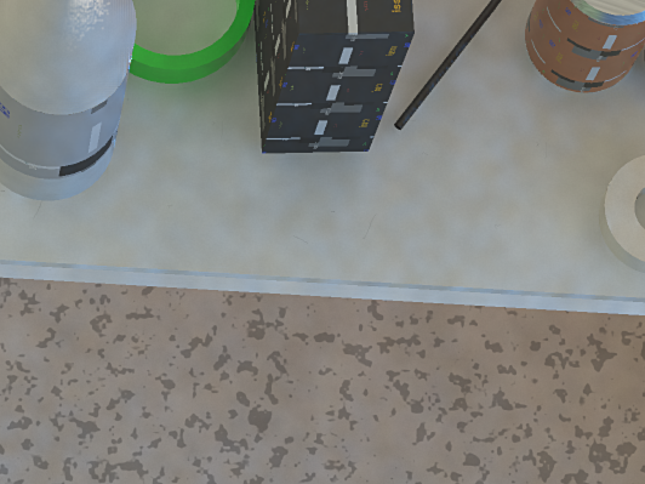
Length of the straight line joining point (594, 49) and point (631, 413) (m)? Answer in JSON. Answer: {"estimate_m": 1.02}
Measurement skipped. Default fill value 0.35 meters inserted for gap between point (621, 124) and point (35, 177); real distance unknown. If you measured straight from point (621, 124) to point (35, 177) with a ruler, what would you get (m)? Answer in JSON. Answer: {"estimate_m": 0.34}
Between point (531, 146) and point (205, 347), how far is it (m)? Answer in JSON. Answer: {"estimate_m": 0.94}
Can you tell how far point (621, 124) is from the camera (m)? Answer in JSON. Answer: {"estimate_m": 2.21}
